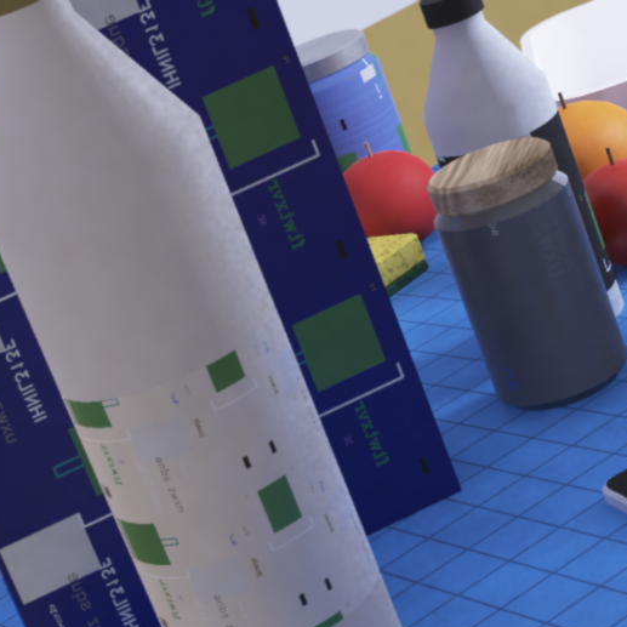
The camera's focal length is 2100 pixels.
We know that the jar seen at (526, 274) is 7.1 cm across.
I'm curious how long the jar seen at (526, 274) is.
14.2 cm
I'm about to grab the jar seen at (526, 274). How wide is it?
7.1 cm
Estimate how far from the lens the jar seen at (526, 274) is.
107.9 cm
